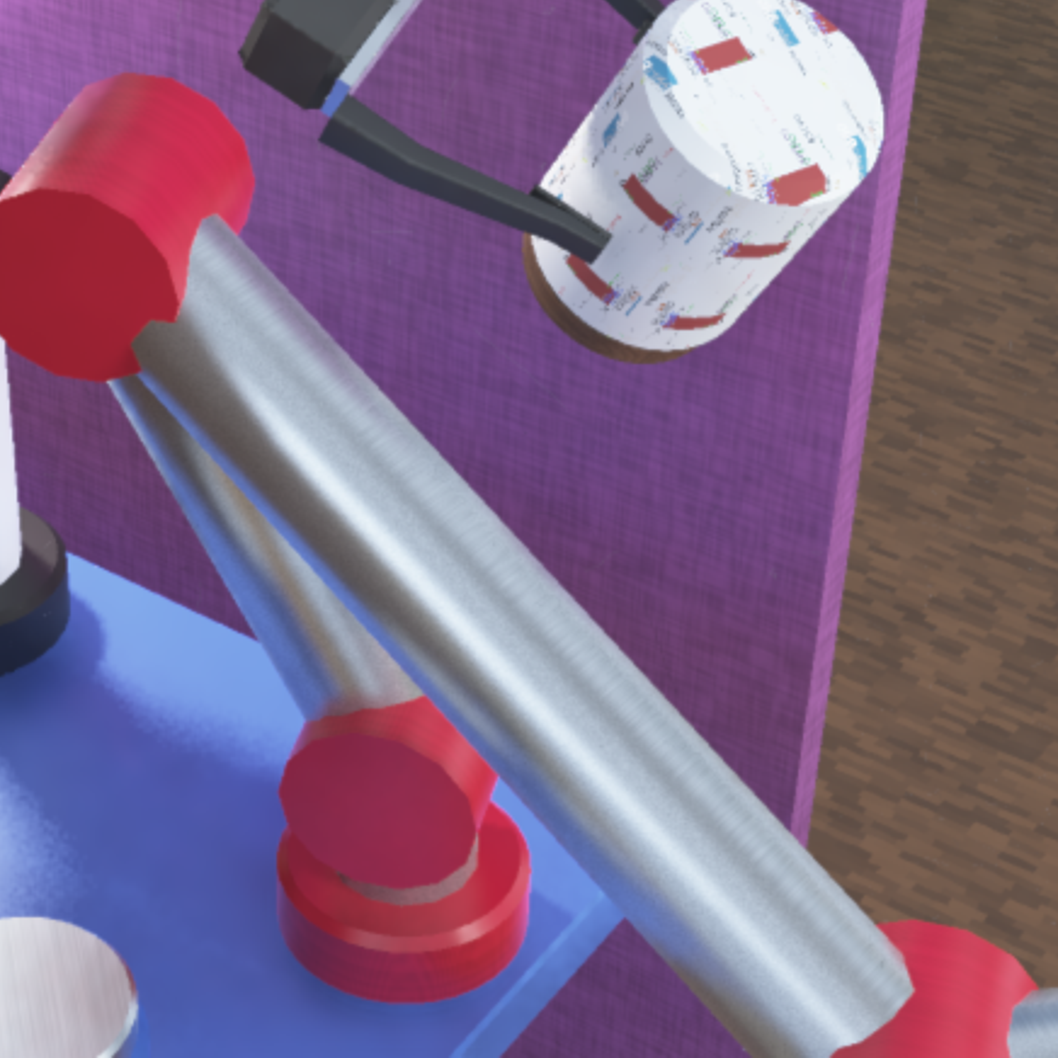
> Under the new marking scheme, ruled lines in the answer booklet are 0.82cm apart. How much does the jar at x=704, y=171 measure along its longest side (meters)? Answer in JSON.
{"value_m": 0.146}
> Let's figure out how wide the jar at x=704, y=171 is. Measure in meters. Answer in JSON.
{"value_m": 0.085}
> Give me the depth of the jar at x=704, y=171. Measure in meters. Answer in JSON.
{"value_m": 0.915}
